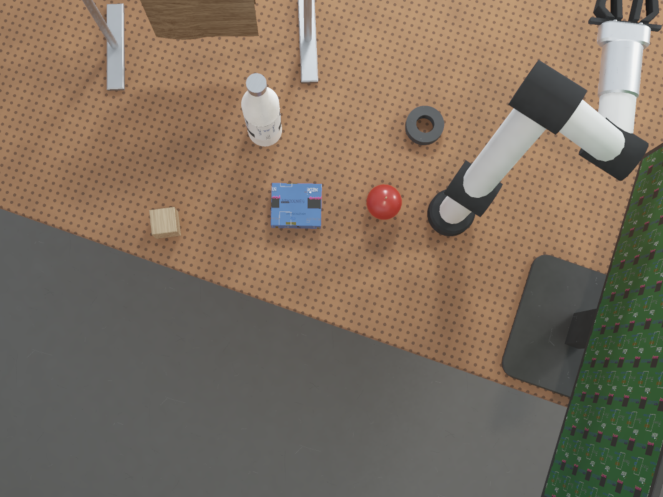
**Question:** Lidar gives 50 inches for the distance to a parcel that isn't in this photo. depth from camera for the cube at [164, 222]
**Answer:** ~51 inches

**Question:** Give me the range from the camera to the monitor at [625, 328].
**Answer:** ~42 inches

